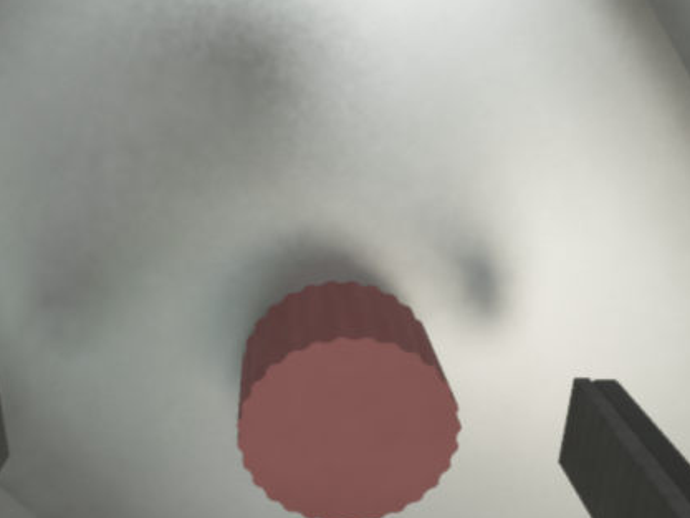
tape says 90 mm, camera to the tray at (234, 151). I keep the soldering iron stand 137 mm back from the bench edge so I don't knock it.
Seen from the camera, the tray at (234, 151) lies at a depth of 90 mm.
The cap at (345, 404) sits 85 mm from the camera.
